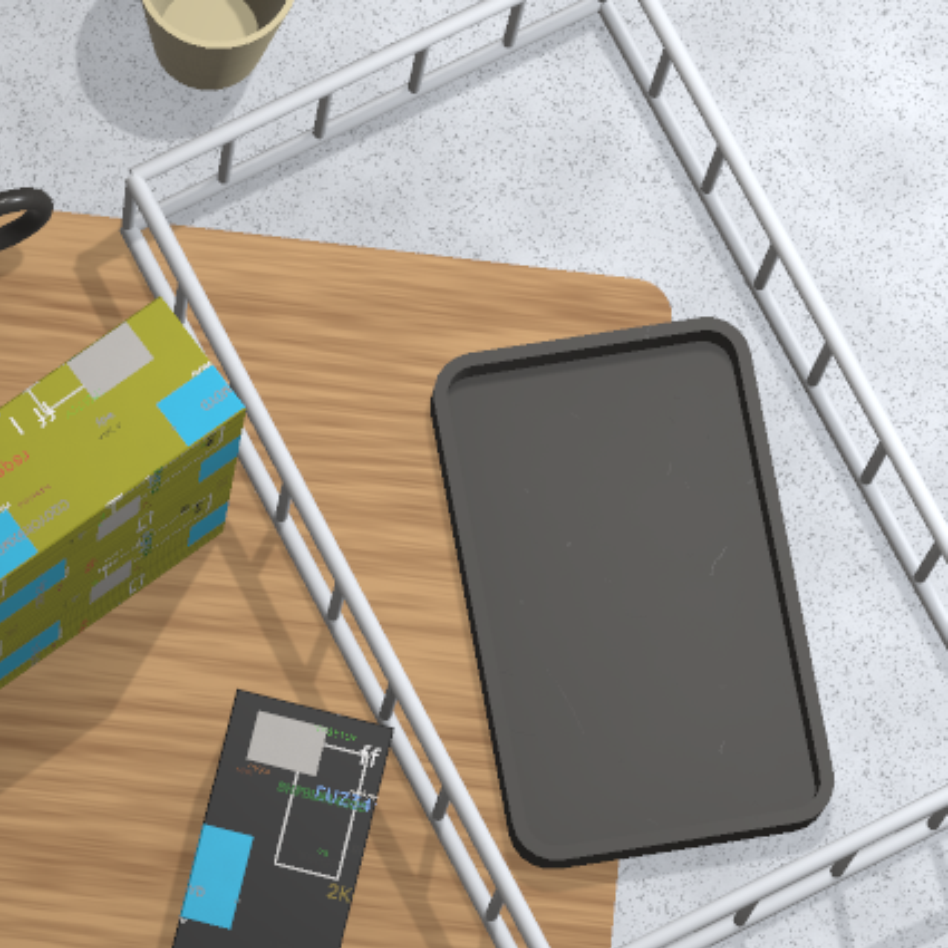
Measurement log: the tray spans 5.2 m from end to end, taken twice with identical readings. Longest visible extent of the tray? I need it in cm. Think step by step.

5.2 m can't be right, so I'll go by the picture.
Distance from the camera ≈ 291.6 cm
Edges: (584, 336), (679, 849)
Size in pixels = sqrt((679 - 584)^2 + (849 - 336)^2) = 522 px
Focal length ≈ 6780 px
True size = distance from the camera * size in pixels / focal length = 291.6 * 522 / 6780 = 22.5 cm
